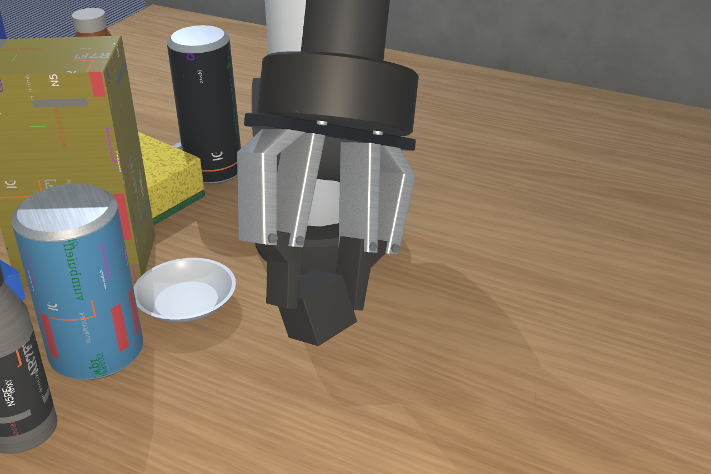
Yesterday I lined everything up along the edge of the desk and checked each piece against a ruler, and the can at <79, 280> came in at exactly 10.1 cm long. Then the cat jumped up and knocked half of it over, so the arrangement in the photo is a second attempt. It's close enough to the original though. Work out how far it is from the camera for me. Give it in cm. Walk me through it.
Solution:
Physical size = 10.1 cm, as given
Endpoints: (57, 186), (105, 377)
Apparent size = sqrt((105 - 57)^2 + (377 - 186)^2) = 197 px
Focal length ≈ 970 px
Depth = focal length * physical size / apparent size = 970 * 10.1 / 197 = 49.7 cm
